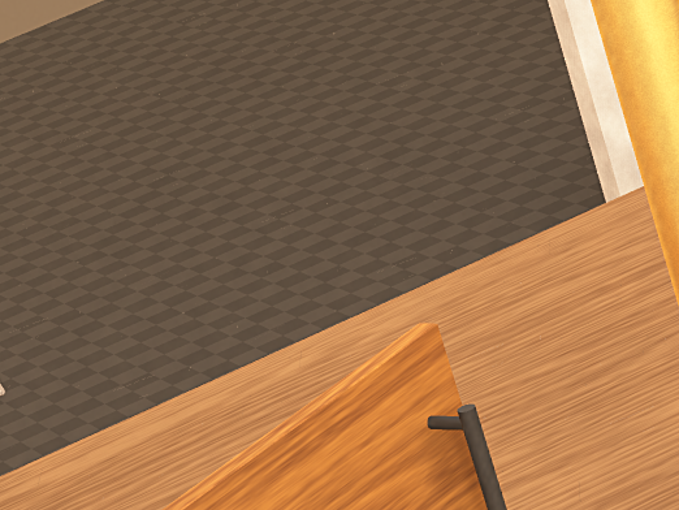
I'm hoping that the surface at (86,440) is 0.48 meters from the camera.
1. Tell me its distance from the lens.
Around 3.02 meters.
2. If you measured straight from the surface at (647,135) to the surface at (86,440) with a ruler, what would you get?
Around 0.94 meters.
